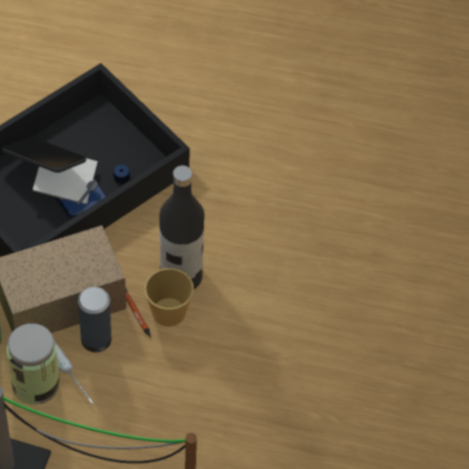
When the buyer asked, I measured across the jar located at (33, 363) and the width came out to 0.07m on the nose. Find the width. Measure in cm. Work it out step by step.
Actual size ≈ 7.0 cm (your figure)
Answer: 7.0 cm
